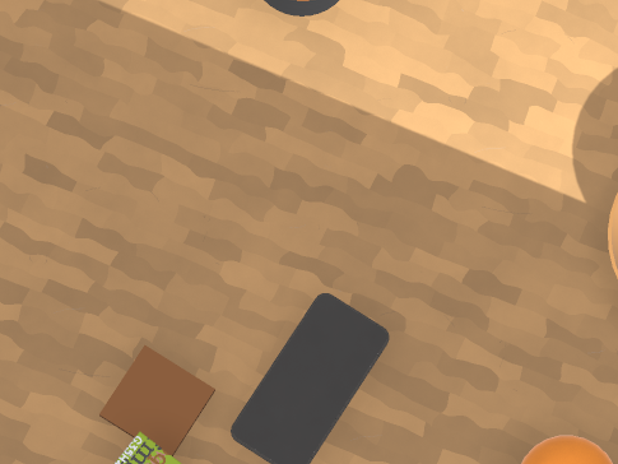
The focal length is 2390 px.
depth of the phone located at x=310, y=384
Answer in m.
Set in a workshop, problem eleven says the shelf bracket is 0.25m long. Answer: Approximately 1.98m
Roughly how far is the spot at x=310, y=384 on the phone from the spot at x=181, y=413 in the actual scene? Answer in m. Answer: Approximately 0.11m
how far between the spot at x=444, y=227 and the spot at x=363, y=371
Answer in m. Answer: Approximately 0.14m
